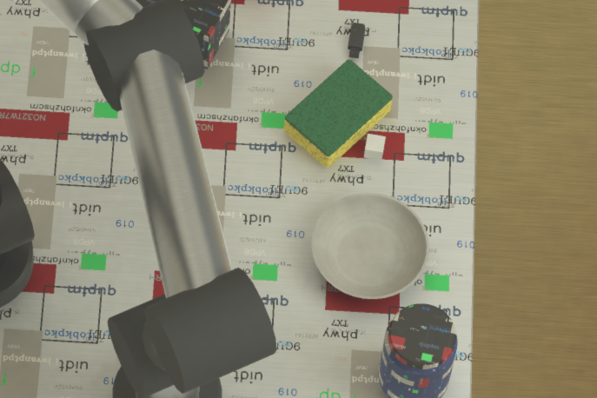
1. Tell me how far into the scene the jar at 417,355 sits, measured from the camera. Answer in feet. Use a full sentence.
Along the camera's viewing axis, the jar at 417,355 is 10.9 feet out.
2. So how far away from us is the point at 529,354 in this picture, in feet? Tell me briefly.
The point at 529,354 sits 14.1 feet from the camera.
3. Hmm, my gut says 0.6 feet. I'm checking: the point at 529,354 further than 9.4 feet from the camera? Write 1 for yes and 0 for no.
1
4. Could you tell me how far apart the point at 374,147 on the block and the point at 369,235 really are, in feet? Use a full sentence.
In the real scene, the point at 374,147 on the block and the point at 369,235 are separated by 0.4 feet, point to point.
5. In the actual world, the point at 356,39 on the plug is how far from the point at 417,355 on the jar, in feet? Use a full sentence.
The vector from the point at 356,39 on the plug to the point at 417,355 on the jar has a length of 1.6 feet.
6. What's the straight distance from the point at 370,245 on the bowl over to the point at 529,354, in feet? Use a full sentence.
Going straight from the point at 370,245 on the bowl to the point at 529,354 covers 2.7 feet.
